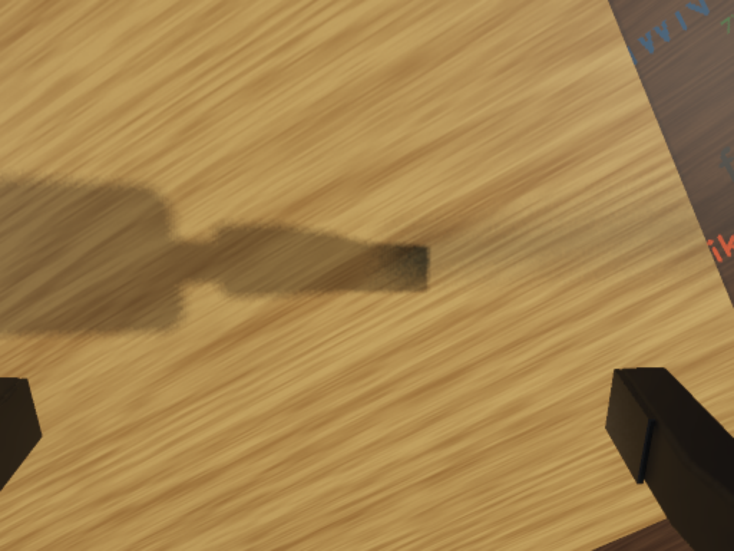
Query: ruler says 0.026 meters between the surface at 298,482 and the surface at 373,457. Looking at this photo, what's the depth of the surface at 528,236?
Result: ~0.172 meters
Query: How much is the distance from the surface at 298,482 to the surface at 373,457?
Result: 0.026 meters
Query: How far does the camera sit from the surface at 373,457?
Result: ~0.201 meters
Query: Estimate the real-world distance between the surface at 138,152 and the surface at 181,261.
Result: ~0.031 meters
